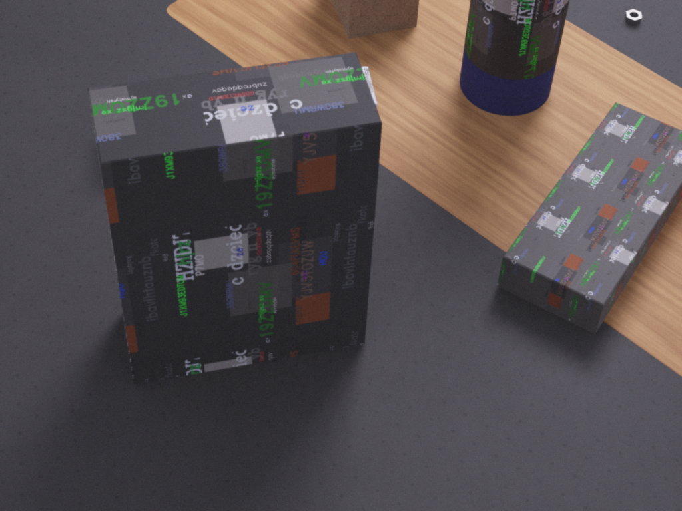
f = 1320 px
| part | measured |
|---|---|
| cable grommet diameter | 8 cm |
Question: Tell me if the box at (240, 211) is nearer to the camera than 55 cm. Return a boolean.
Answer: false

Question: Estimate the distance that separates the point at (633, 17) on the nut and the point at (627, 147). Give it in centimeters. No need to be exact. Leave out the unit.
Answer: 20

